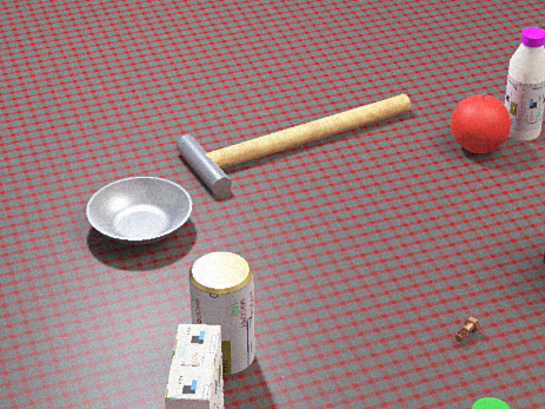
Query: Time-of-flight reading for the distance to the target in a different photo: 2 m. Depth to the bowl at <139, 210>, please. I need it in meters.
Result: 1.6 m
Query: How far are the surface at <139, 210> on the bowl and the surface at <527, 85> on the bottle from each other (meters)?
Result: 0.5 m
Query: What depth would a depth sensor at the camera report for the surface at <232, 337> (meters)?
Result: 1.3 m
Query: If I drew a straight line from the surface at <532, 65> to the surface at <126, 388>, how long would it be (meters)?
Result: 0.7 m
